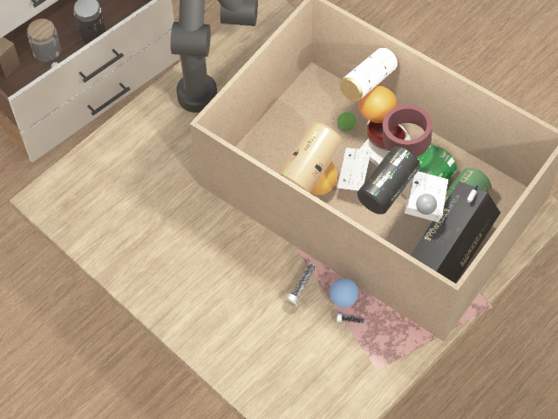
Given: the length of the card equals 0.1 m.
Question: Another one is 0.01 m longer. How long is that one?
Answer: 0.11 m

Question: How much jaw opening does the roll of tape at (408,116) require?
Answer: 0.11 m

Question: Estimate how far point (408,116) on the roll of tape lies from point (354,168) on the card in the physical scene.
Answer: 0.18 m

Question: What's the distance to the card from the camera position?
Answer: 2.9 m

